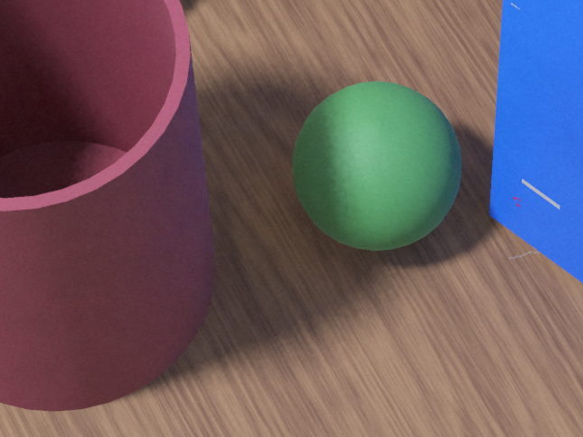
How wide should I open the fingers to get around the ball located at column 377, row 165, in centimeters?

4

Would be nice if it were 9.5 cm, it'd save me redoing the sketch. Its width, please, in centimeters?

4

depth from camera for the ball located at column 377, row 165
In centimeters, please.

67.2

